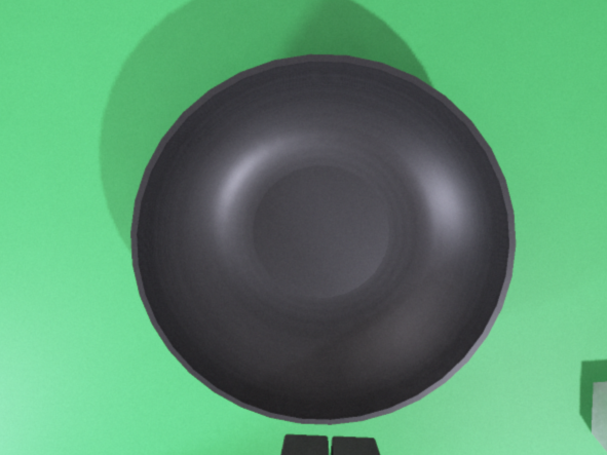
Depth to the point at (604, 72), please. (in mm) 277mm
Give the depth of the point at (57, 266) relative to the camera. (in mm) 309mm
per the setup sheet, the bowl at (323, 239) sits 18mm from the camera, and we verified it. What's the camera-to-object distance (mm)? It looks closer to 297mm, so I'd double-check that 18mm.
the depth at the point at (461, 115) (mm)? 240mm
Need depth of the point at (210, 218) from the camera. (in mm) 289mm
